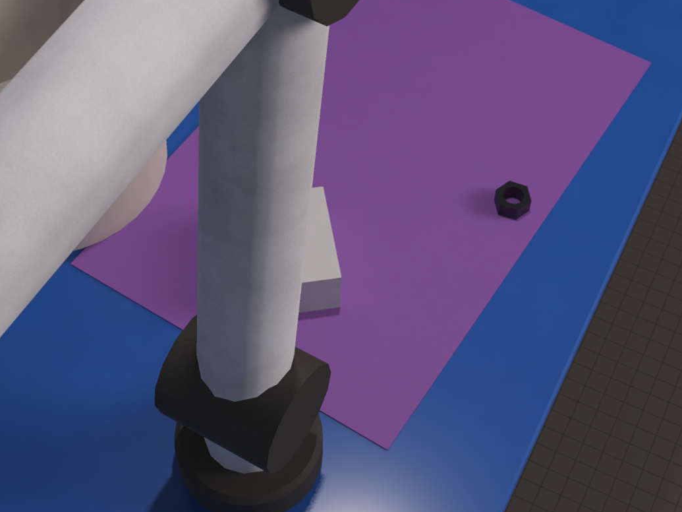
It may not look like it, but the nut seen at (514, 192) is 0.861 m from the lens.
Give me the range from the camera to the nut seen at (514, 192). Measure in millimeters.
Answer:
861 mm.
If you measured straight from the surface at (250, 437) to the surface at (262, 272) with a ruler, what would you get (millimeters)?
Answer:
117 mm.
